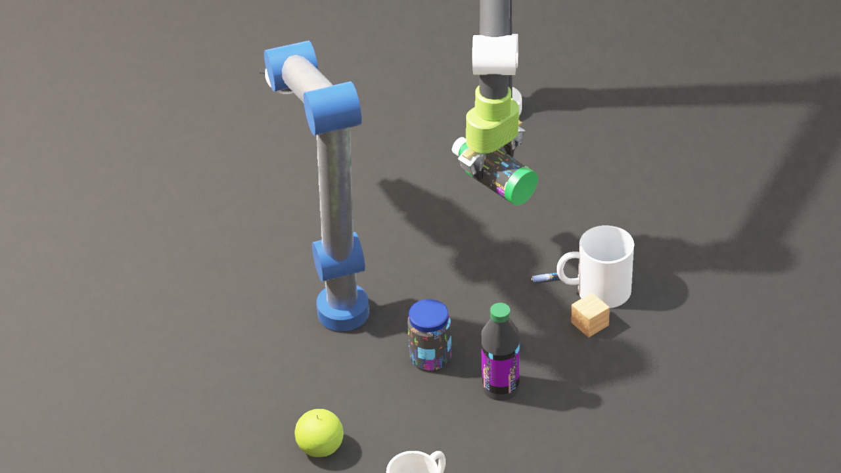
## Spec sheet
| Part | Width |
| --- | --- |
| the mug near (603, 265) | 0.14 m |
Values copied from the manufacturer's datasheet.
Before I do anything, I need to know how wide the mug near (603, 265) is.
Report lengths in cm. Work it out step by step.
Actual size = 14.0 cm, as given
There's nothing to calculate: the width is 14.0 cm.
